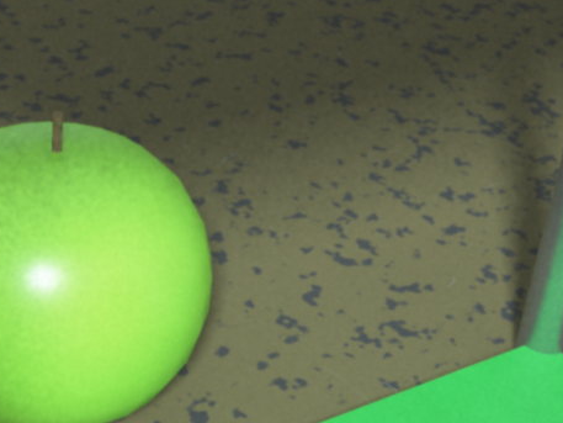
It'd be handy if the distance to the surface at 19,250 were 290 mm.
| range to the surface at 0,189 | 347 mm |
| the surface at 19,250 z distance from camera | 339 mm |
